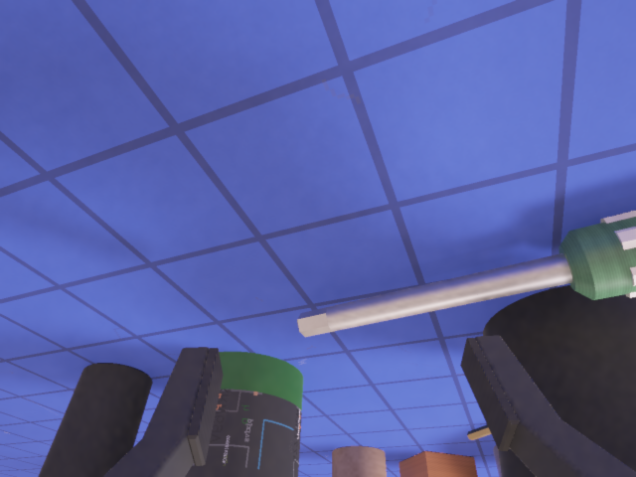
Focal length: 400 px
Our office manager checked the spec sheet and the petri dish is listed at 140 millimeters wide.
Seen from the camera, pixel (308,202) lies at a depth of 96 millimeters.
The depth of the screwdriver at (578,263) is 90 millimeters.
